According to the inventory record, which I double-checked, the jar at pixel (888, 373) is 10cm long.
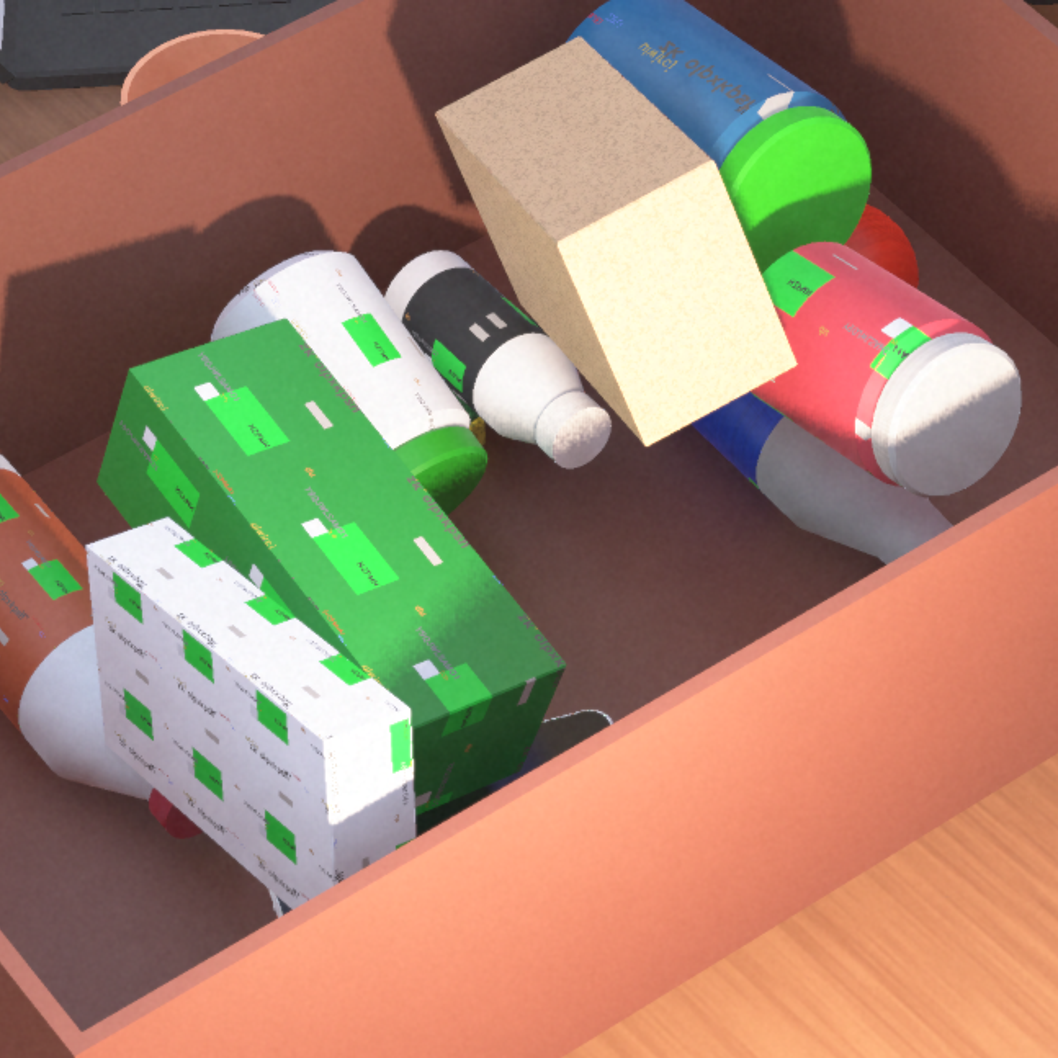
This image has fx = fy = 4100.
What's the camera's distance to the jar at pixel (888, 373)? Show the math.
Real size = 10.0 cm (as stated)
Opposite edges: (775, 309), (1005, 450)
Apparent size = sqrt((1005 - 775)^2 + (450 - 309)^2) = 270 px
Depth = focal length * real size / apparent size = 4100 * 10.0 / 270 = 151.9 cm
